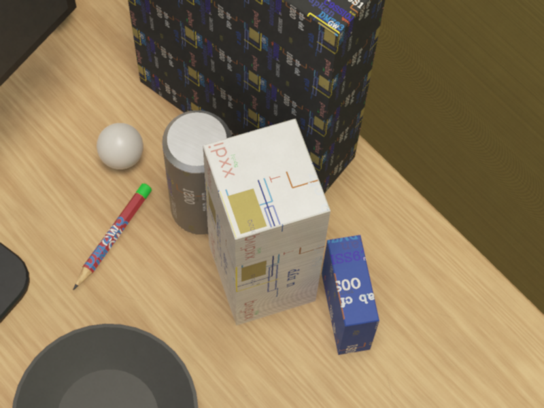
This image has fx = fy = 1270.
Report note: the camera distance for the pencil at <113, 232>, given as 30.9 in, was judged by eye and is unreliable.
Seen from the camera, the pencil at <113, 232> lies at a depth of 41.9 in.
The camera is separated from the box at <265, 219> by 34.4 in.
